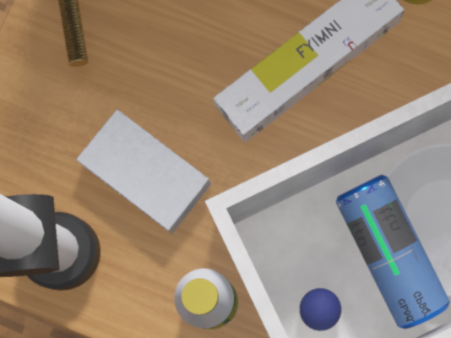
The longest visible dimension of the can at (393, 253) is 13.3 cm.
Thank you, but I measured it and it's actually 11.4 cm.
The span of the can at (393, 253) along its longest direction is 11.4 cm.
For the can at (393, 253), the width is 4.4 cm.
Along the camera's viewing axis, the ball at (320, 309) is 78.3 cm out.
